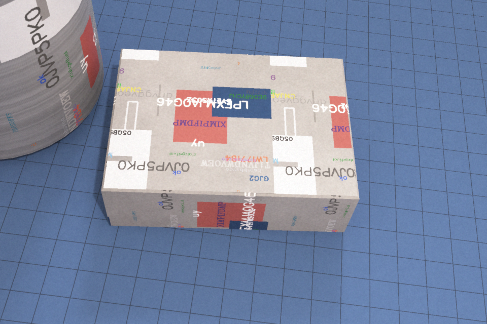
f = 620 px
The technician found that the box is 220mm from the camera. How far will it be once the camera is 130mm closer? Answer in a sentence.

That would be 90mm.

